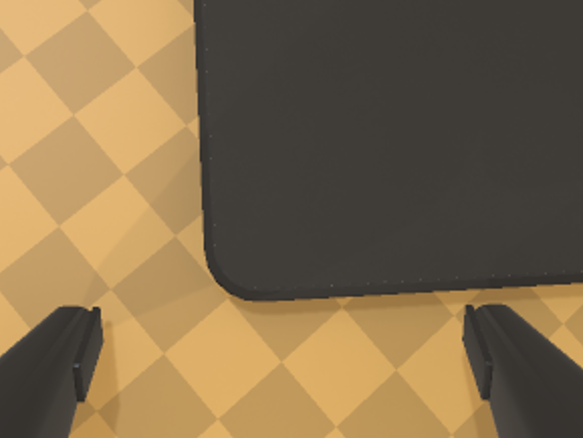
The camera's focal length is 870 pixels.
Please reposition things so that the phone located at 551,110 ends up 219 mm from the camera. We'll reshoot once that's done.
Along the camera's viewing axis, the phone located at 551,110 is 175 mm out.
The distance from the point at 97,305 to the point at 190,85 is 48 mm.
